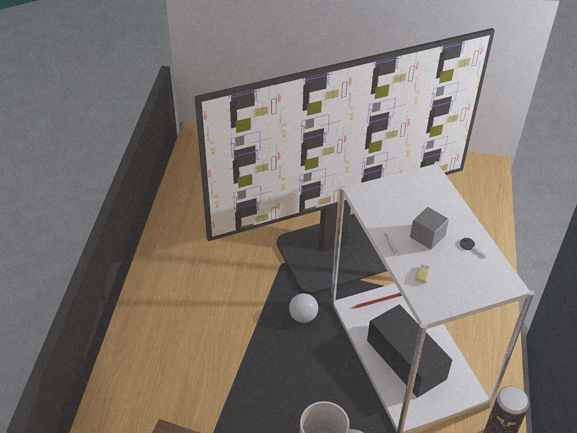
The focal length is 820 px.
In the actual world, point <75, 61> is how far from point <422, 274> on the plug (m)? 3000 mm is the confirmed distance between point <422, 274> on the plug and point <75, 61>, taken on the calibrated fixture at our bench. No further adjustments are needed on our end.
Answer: 3 metres
